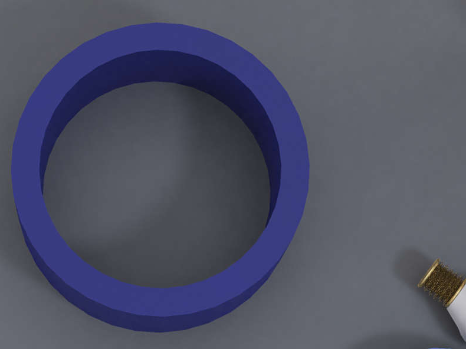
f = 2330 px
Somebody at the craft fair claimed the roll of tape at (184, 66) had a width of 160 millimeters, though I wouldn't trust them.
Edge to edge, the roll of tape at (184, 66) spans 94 millimeters.
